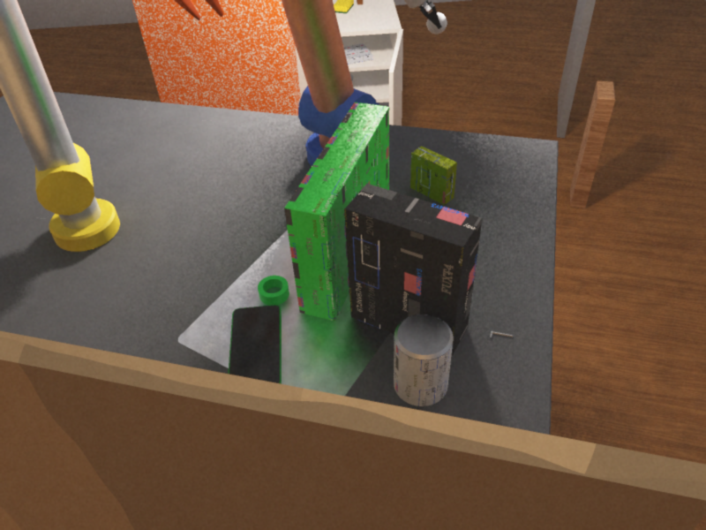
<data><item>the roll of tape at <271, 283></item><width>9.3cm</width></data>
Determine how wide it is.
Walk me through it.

Physical span = 9.3 cm (given)
No estimate is needed, so the answer is 9.3 cm.
